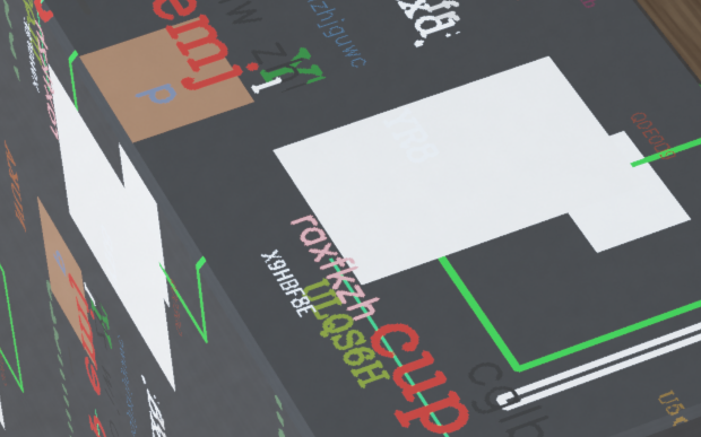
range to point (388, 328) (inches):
15.3
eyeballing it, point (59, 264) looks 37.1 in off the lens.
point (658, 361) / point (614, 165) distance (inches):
1.1
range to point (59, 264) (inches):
18.1
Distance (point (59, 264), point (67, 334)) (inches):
0.5
